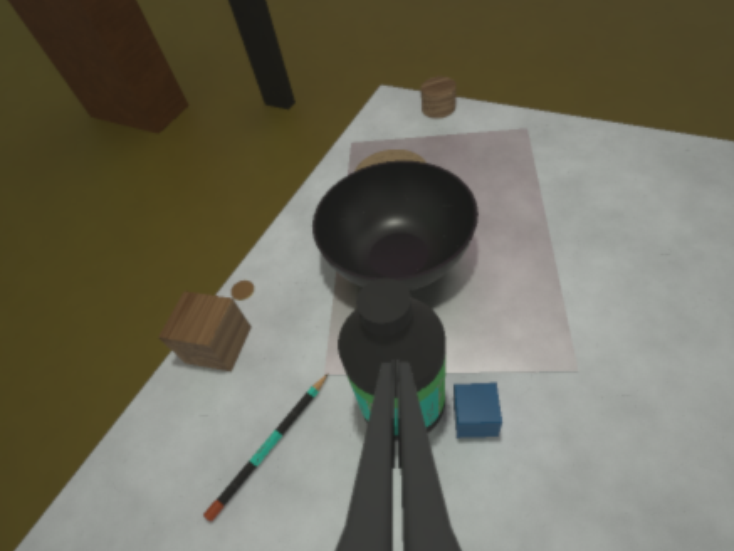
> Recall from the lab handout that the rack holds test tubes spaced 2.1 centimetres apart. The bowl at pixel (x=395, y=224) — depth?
About 46.9 centimetres.
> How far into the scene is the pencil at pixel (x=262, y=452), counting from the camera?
Maybe 33.6 centimetres.
